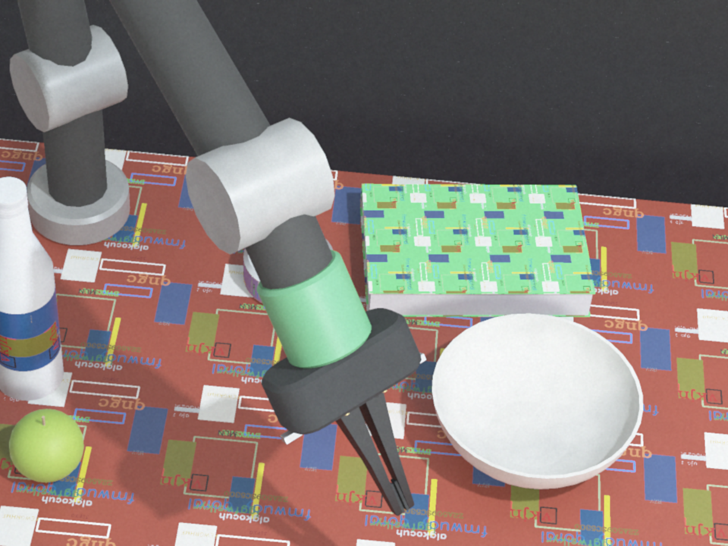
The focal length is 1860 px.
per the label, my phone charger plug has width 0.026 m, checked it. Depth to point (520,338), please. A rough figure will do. 1.7 m
